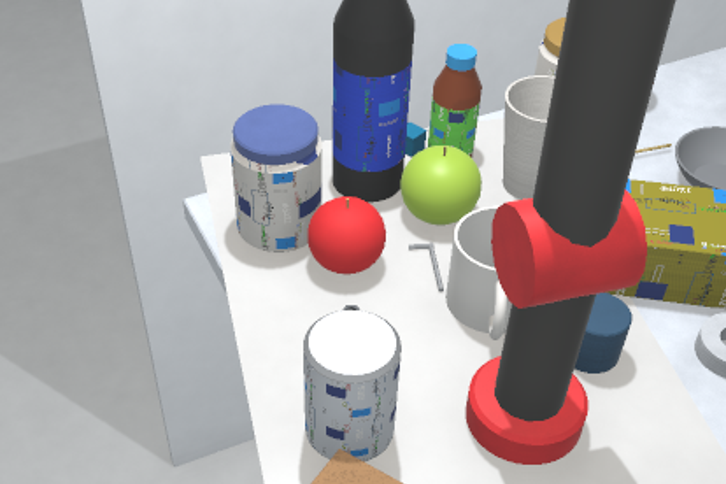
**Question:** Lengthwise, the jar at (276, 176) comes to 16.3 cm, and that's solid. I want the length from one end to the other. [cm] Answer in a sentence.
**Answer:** The true length of the jar at (276, 176), not its pixel size, is 16.3 cm.

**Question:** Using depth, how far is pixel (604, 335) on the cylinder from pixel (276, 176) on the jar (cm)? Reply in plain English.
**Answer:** Straight-line distance, pixel (604, 335) on the cylinder to pixel (276, 176) on the jar: 37.3 cm.

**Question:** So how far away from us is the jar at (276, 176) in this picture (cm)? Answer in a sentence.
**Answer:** The scene depth at the jar at (276, 176) is 100.7 cm.

